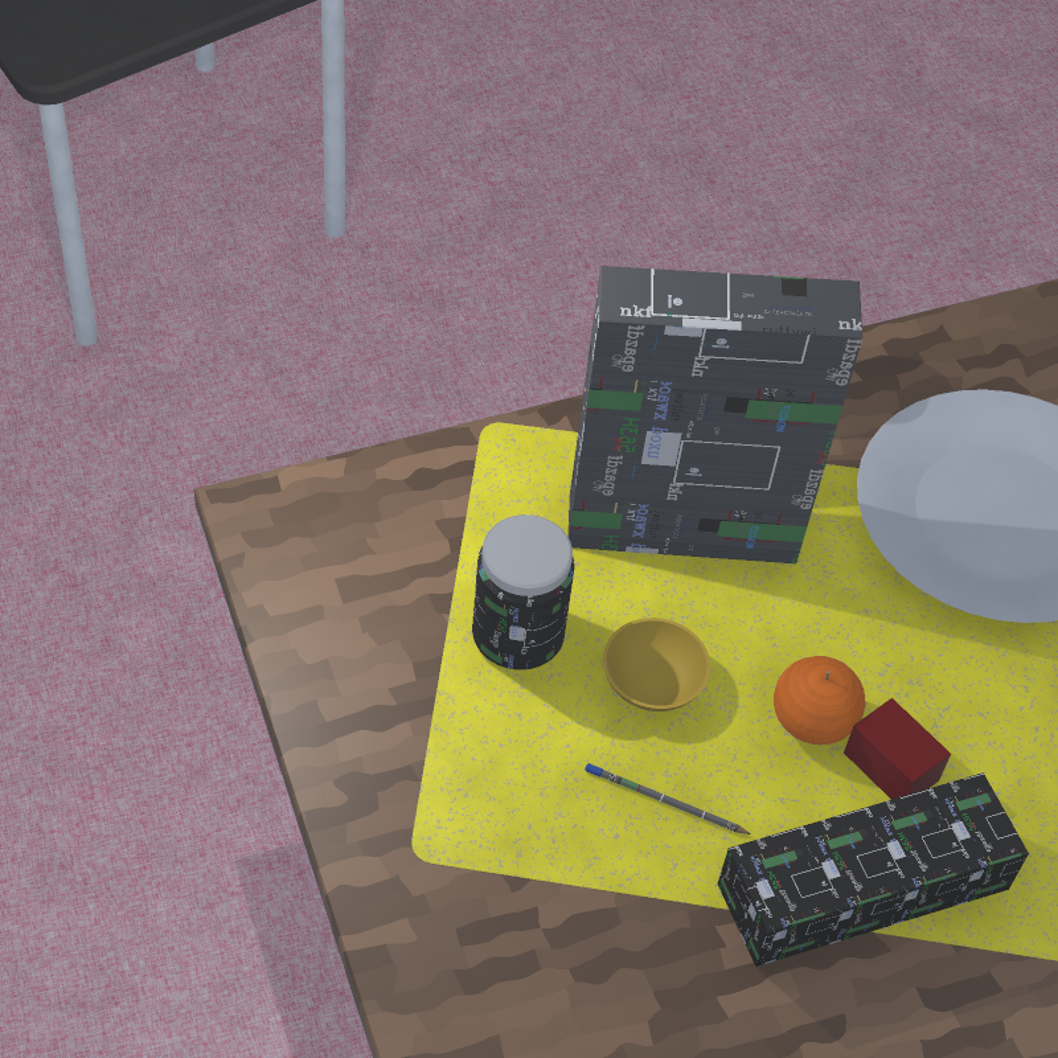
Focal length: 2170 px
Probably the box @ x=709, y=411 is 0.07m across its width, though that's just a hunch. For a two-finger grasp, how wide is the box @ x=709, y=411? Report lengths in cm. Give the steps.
Distance: about 169.4 cm
Opposite edges: (582, 405), (836, 423)
Size in pixels = sqrt((836 - 582)^2 + (423 - 405)^2) = 255 px
Actual size = distance * size in pixels / focal length = 169.4 * 255 / 2170 = 19.9 cm
